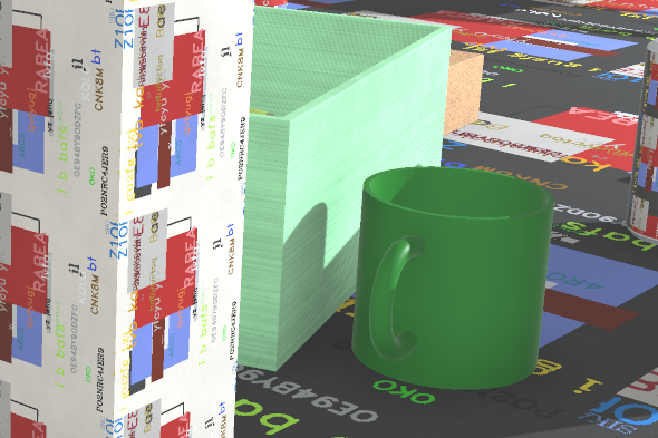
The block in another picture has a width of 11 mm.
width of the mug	88 mm
